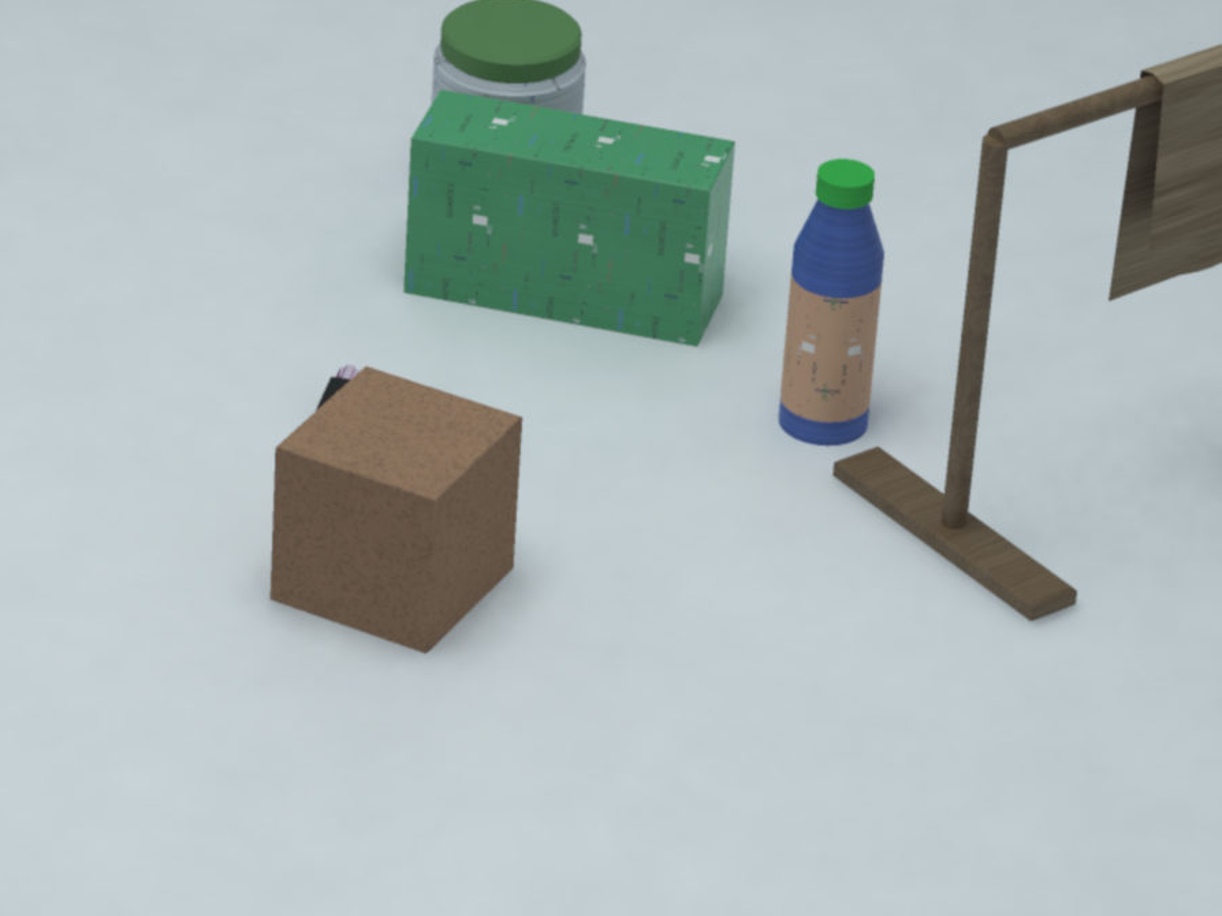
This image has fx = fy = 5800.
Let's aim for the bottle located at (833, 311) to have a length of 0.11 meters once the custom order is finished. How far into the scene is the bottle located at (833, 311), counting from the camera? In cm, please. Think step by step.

True size: about 15.8 cm
Edge pixels: (821, 445), (847, 159)
Apparent size = sqrt((847 - 821)^2 + (445 - 159)^2) = 287 px
Depth = focal length * true size / apparent size = 5800 * 15.8 / 287 = 319.3 cm
